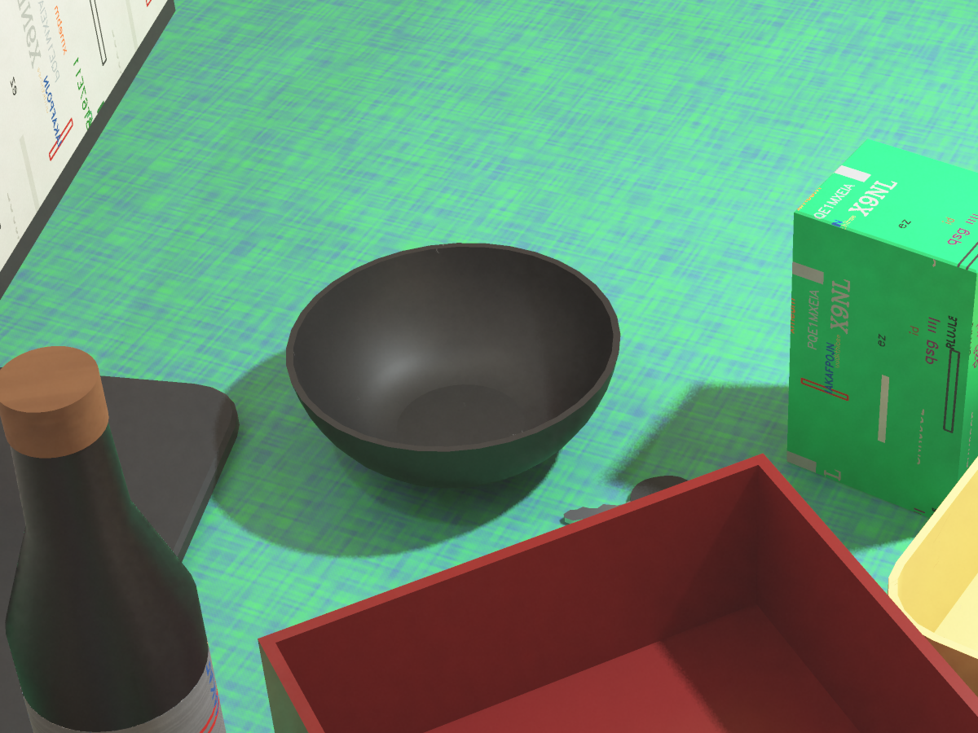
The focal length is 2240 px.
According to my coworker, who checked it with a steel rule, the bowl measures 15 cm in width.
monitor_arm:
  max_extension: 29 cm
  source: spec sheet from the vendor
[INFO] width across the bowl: 15 cm
